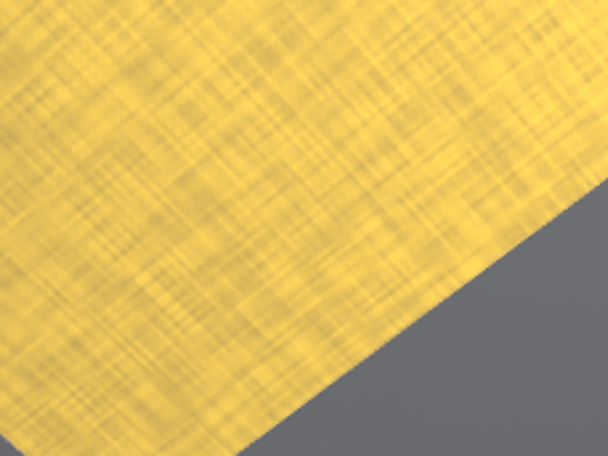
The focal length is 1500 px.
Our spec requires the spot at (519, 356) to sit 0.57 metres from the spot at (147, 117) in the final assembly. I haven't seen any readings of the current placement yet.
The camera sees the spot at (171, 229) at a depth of 0.45 metres.
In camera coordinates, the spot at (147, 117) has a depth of 0.44 metres.
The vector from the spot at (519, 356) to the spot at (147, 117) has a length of 1.06 metres.
